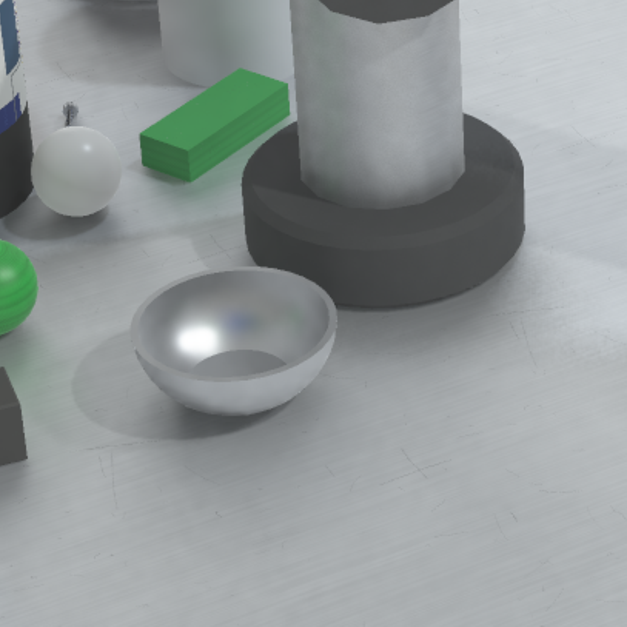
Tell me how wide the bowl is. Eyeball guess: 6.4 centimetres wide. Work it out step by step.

Depth ~ 111.7 cm
Endpoints: (133, 341), (333, 341)
Span in the image = 333 - 133 = 200 px
Focal length ~ 2870 px
Actual span = depth * span in the image / focal length = 111.7 * 200 / 2870 = 7.8 cm
